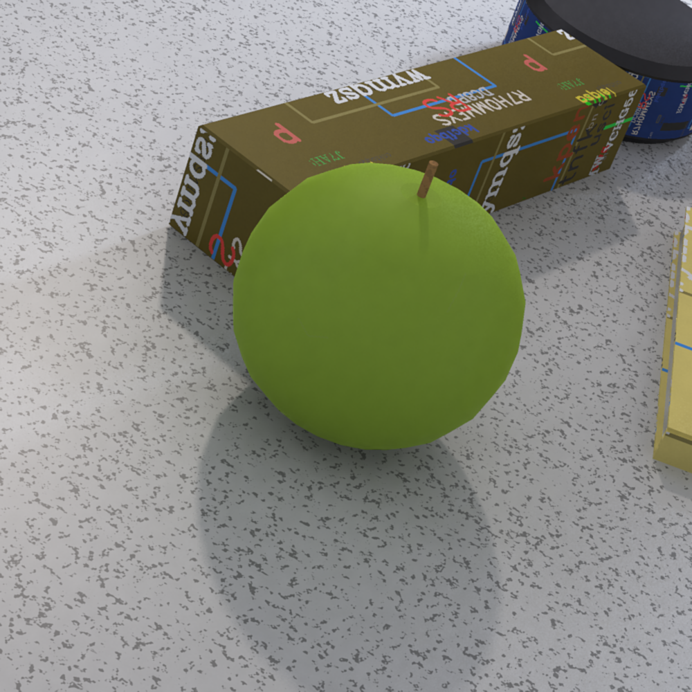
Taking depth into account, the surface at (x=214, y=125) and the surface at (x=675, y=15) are 263 mm apart.
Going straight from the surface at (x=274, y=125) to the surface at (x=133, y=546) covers 166 mm.
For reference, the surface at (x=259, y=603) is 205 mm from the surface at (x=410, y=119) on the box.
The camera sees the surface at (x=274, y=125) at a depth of 592 mm.
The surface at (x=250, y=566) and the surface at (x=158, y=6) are 298 mm apart.
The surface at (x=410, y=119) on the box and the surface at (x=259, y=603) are 205 mm apart.
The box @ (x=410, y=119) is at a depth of 623 mm.
